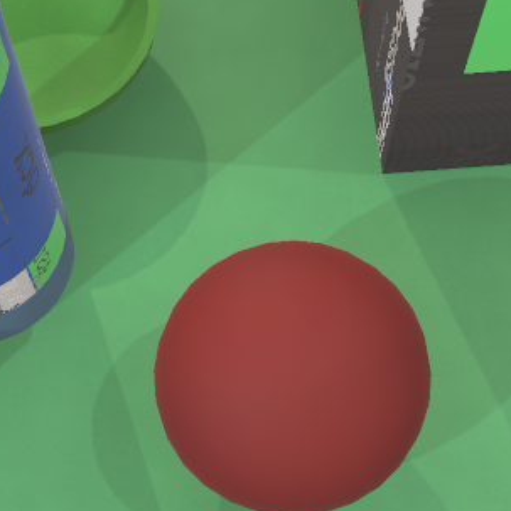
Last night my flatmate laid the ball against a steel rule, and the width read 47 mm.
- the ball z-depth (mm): 166
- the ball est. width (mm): 47
